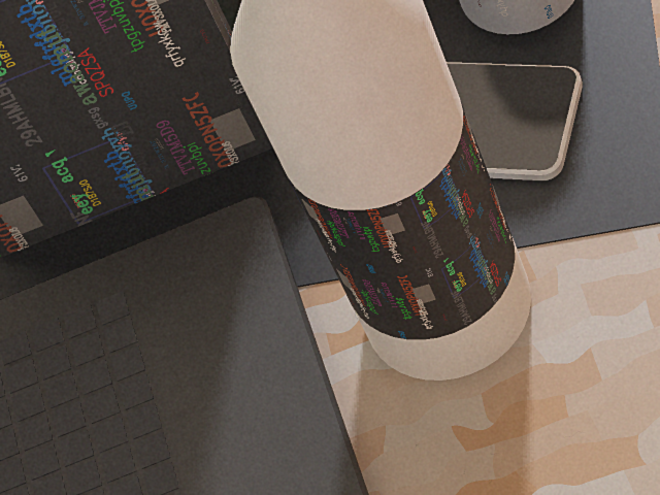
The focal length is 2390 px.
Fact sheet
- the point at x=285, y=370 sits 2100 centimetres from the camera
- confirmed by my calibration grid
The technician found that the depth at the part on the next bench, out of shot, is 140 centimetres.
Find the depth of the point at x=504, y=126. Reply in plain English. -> 127.6 centimetres or so.
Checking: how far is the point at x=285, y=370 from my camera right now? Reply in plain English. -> I think there's been a mix-up: it looks like 122.3 centimetres, not 2100 centimetres.
